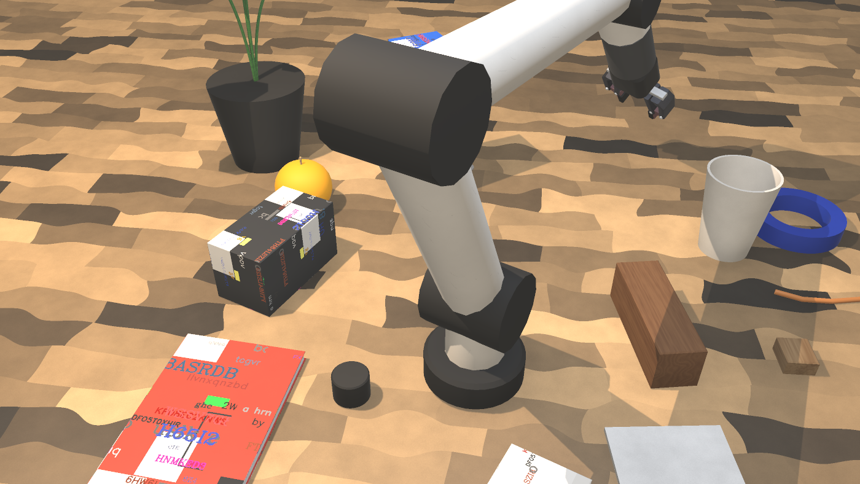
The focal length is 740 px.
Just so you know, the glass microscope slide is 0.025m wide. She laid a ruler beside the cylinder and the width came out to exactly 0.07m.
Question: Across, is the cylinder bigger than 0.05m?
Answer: yes

